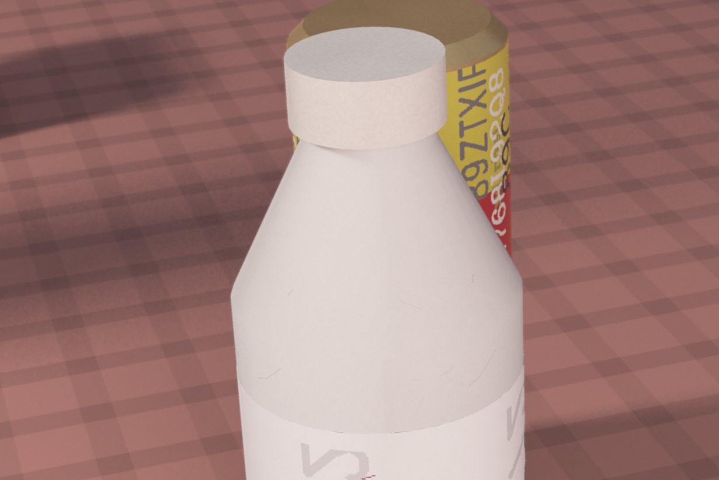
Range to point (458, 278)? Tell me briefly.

About 341 millimetres.

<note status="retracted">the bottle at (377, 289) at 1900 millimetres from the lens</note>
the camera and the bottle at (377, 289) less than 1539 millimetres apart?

yes

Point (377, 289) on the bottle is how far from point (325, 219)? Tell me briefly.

It comes to 16 millimetres.

